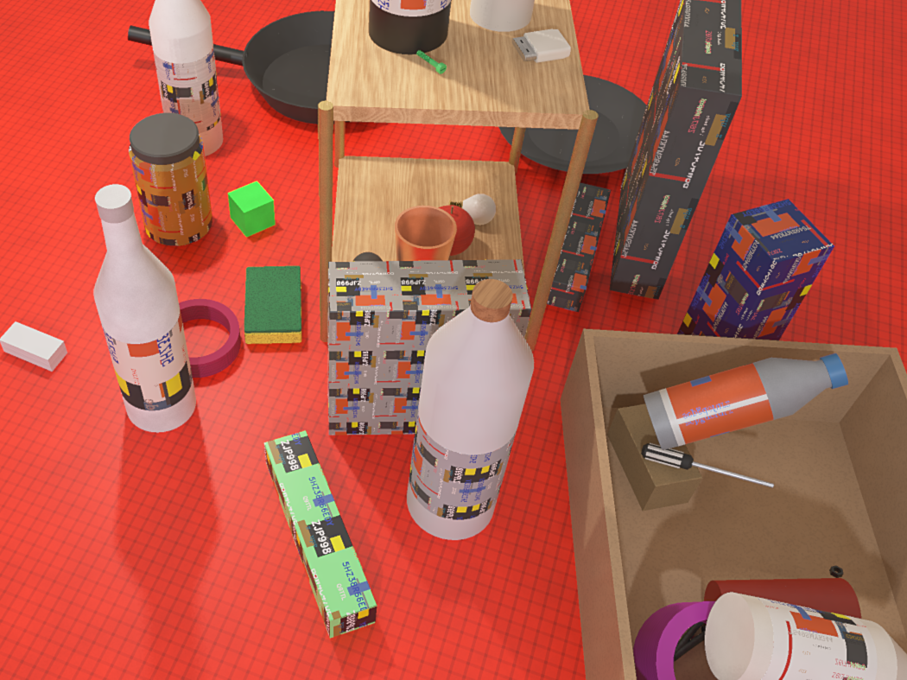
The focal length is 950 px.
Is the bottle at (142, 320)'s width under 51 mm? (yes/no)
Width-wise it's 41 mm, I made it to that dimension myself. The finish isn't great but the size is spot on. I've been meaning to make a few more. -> Yes
